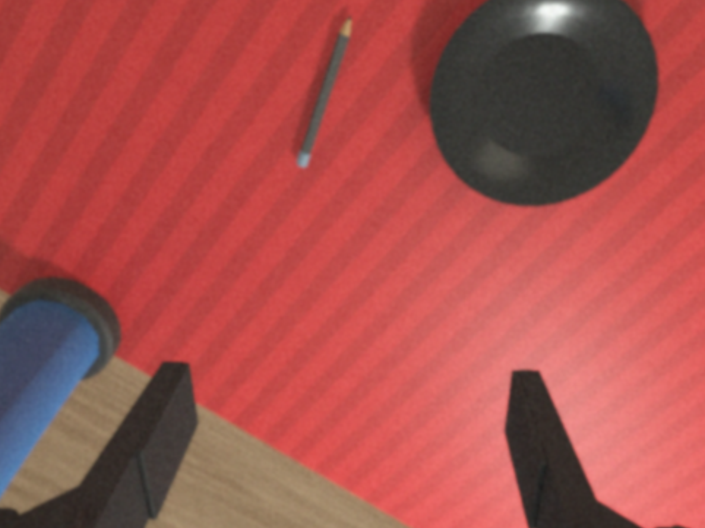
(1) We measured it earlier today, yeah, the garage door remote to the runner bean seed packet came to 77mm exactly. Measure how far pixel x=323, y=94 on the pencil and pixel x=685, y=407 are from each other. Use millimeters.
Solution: Approximately 405mm.
